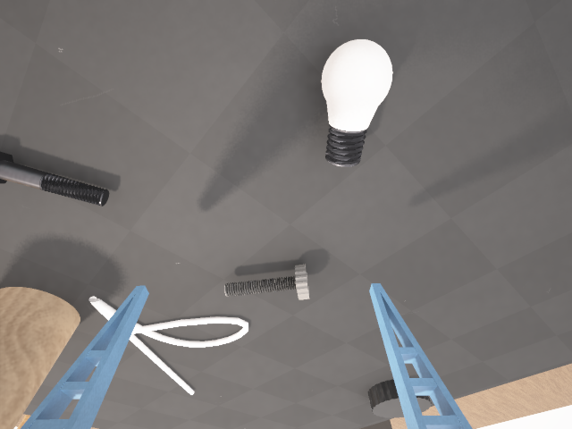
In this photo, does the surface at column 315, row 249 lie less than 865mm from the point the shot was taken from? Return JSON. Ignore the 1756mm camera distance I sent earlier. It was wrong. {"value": true}
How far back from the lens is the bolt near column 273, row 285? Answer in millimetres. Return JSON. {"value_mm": 153}
